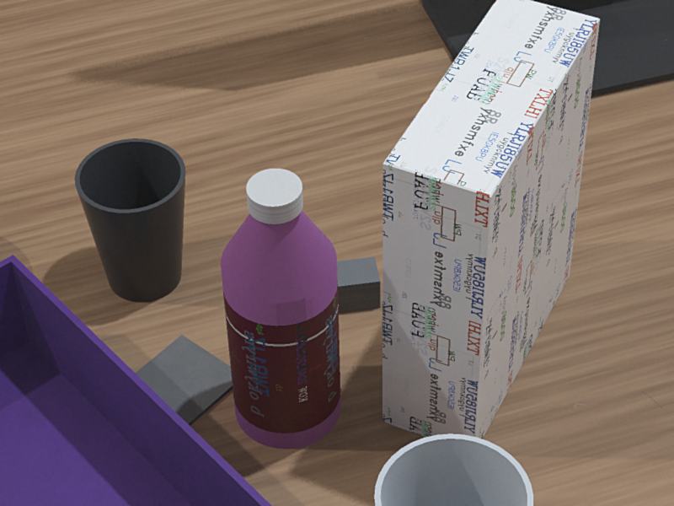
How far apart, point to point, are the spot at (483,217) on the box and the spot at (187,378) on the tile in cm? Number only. 26.5
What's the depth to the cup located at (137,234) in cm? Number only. 100.7
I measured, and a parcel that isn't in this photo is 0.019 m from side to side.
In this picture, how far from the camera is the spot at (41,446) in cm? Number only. 97.4
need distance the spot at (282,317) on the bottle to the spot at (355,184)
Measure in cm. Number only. 26.4
